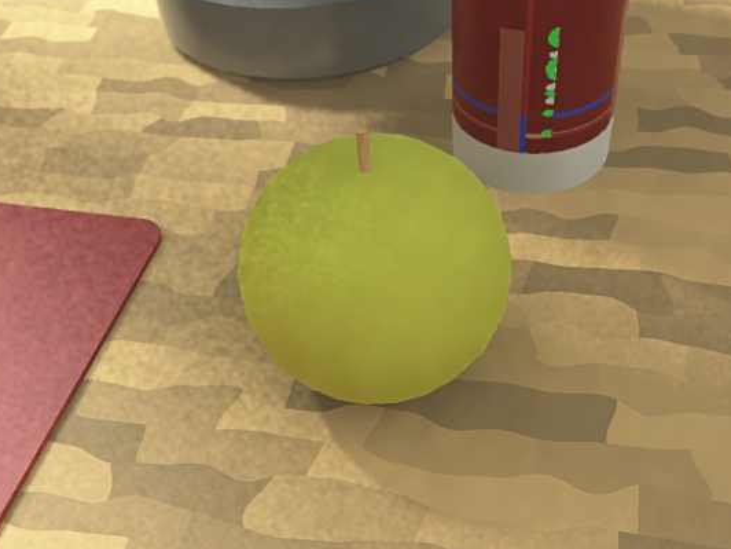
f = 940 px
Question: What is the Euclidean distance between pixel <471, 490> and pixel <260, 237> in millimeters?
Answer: 74

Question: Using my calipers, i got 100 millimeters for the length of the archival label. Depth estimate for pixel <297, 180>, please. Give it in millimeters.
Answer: 204

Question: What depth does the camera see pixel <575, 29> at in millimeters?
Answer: 243

